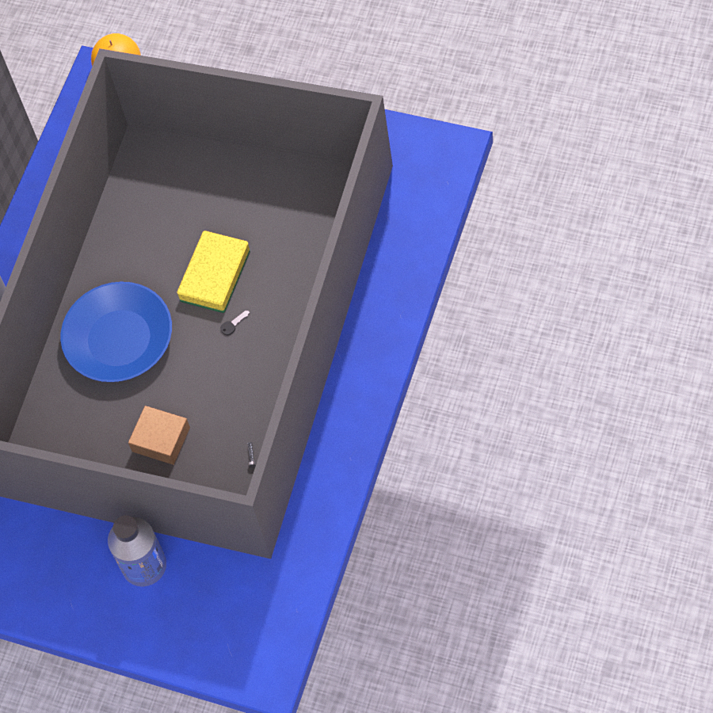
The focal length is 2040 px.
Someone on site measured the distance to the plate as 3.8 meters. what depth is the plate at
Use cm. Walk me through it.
Distance from the camera ≈ 380.0 cm (as stated)
No estimate is needed, so the answer is 380.0 cm.
